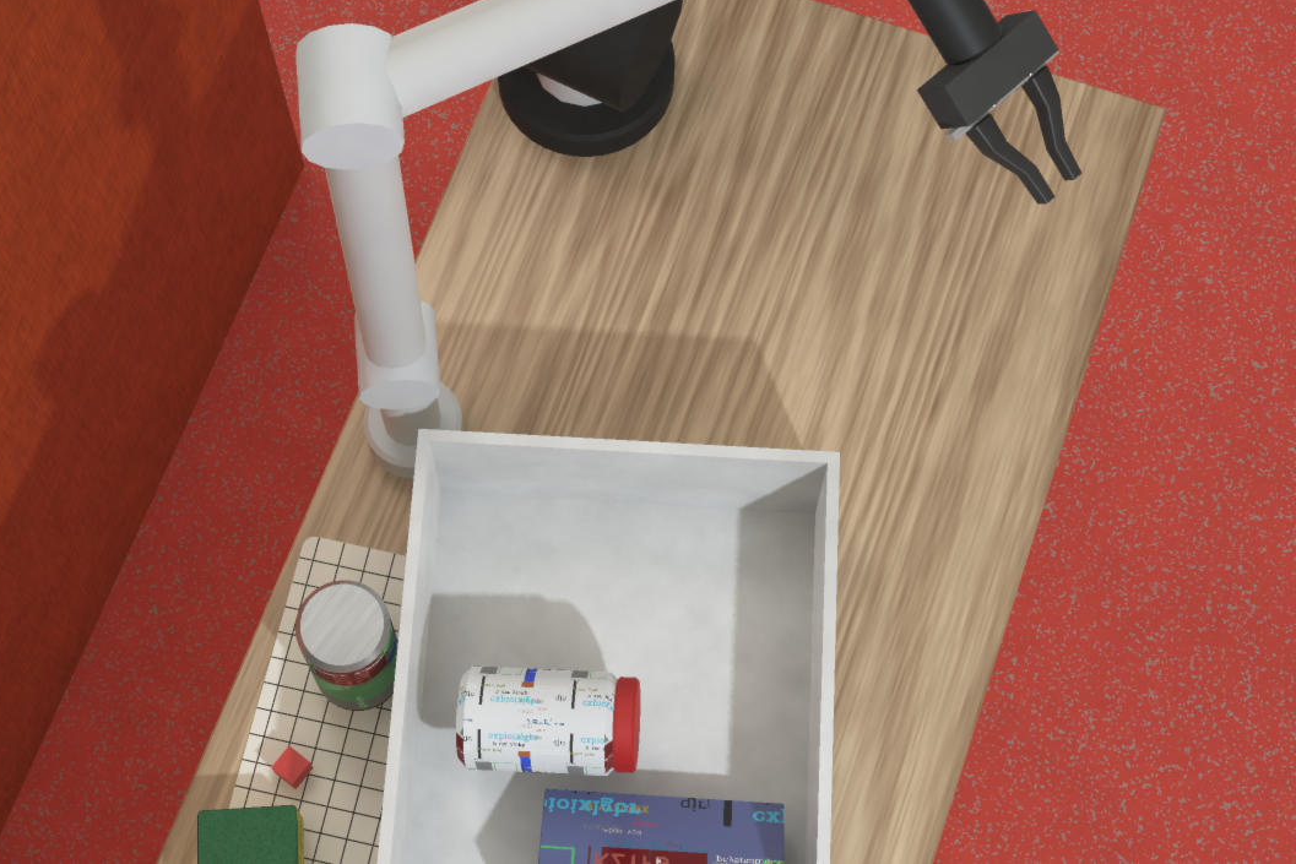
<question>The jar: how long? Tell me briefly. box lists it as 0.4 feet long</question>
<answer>It's 0.4 feet long.</answer>
